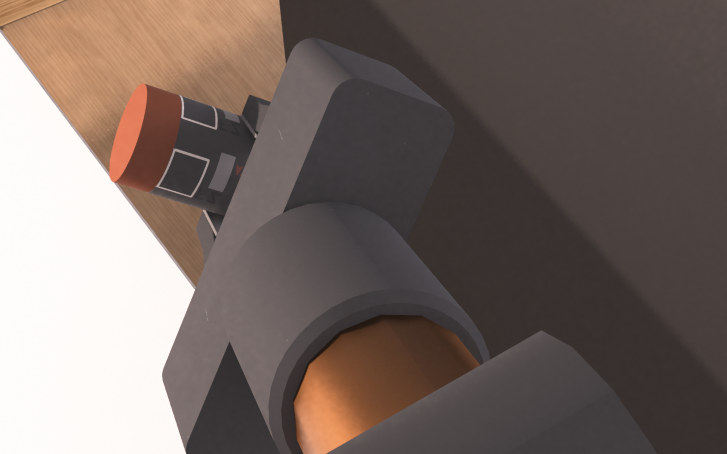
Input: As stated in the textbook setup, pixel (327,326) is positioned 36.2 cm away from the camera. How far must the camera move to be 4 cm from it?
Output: 32.2 cm
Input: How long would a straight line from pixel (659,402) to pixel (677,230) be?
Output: 30.3 cm
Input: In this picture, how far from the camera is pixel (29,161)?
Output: 92.3 cm
